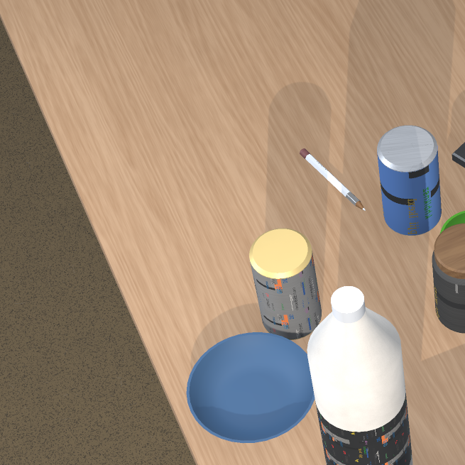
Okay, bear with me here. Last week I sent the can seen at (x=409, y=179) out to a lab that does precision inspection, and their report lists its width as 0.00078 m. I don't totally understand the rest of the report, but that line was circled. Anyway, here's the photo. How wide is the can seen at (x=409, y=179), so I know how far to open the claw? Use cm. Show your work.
0.00078 m can't be right, so I'll go by the picture.
Distance ≈ 202.5 cm
Endpoints: (380, 182), (439, 178)
Size in pixels = √((439 - 380)² + (182 - 178)²) = 59 px
Focal length ≈ 1850 px
True size = distance · size in pixels / focal length = 202.5 · 59 / 1850 = 6.5 cm
